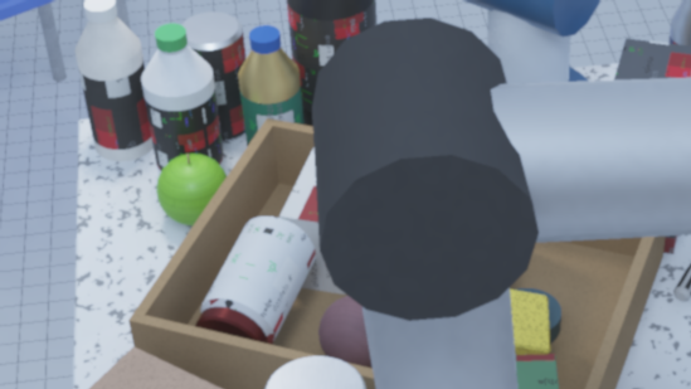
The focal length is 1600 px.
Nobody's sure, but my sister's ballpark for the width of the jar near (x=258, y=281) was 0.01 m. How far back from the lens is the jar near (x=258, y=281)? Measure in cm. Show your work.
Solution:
Real size ≈ 6.8 cm
Edge pixels: (224, 264), (293, 300)
Size in pixels = √((293 - 224)² + (300 - 264)²) = 78 px
Distance from the camera = focal length × real size / size in pixels = 1600 × 6.8 / 78 = 139.5 cm
